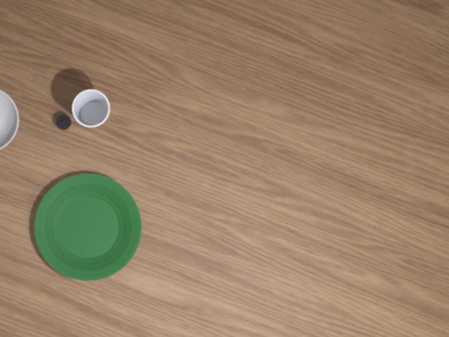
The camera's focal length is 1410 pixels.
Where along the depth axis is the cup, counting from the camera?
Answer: 9.3 feet.
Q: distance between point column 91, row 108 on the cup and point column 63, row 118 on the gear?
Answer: 0.2 feet.
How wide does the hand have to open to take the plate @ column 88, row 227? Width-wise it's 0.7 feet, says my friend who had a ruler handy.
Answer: 0.7 feet.
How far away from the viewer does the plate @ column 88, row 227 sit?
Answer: 9.4 feet.
